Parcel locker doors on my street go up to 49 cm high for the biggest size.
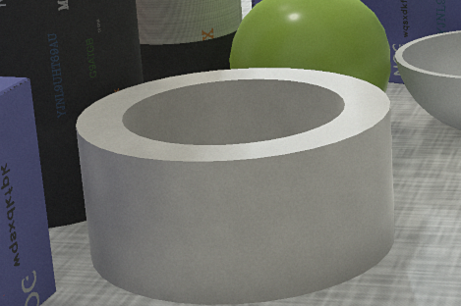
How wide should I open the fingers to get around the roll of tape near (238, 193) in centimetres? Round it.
Something like 10 cm.
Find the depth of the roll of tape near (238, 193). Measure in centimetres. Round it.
Roughly 41 cm.
